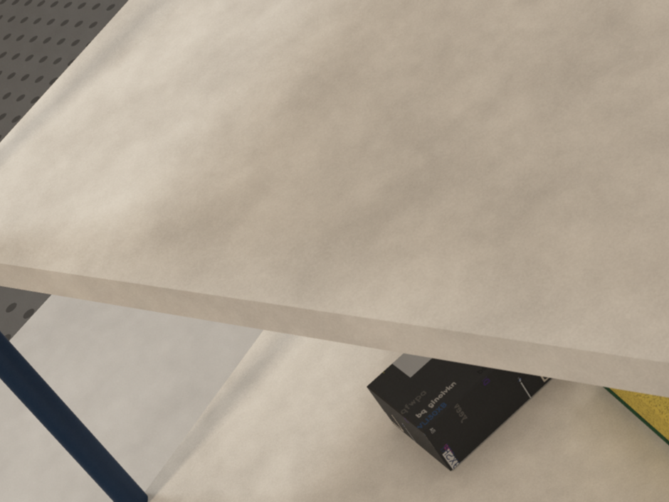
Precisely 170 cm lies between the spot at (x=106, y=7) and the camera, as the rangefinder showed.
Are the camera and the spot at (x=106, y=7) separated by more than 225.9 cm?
Nope

